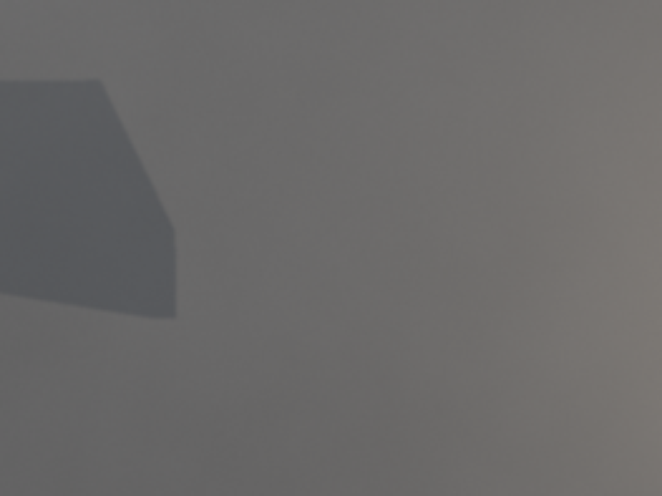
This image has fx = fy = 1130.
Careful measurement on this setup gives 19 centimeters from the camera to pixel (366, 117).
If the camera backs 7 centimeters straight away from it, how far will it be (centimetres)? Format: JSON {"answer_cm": 26}
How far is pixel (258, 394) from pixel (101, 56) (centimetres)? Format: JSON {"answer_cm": 6.3}
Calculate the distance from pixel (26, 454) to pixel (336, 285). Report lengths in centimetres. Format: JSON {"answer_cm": 6.3}
